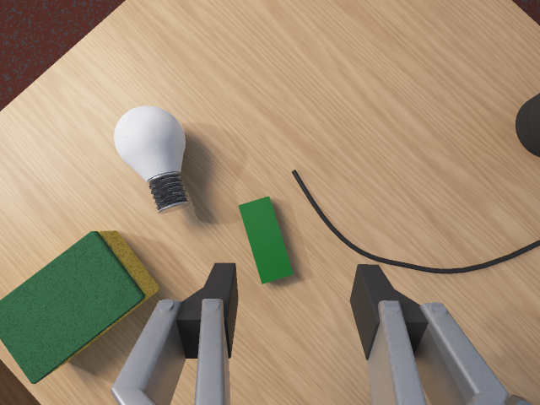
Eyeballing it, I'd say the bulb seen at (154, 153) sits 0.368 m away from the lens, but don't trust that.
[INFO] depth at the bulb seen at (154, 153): 0.215 m
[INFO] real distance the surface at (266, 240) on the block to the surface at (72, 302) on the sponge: 0.147 m
